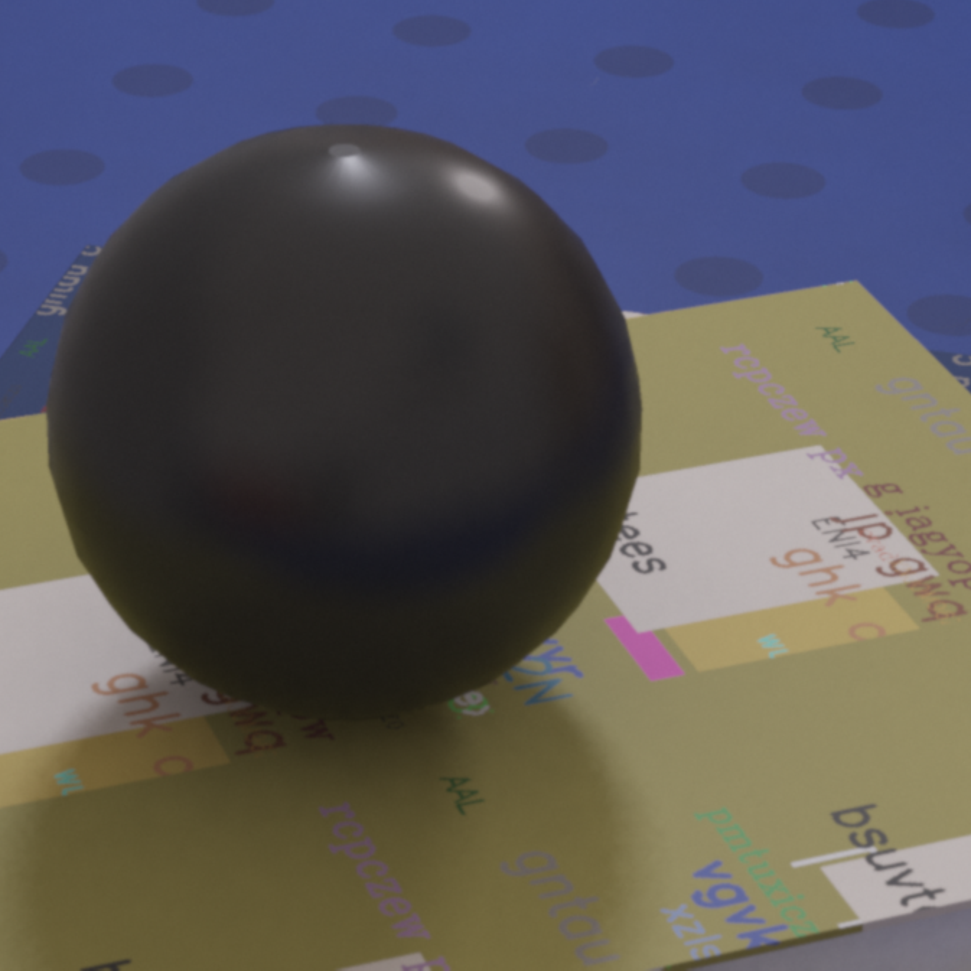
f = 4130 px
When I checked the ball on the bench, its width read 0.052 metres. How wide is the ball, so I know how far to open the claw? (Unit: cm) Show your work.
Physical span = 5.2 cm, as given
Answer: 5.2 cm
